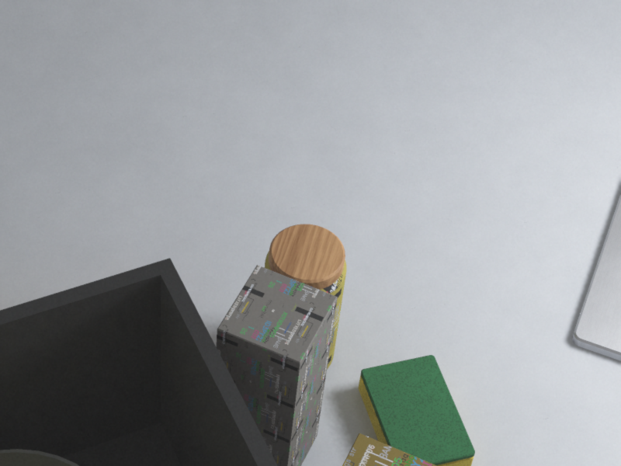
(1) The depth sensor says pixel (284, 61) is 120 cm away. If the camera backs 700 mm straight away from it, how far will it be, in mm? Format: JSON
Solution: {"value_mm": 1900}
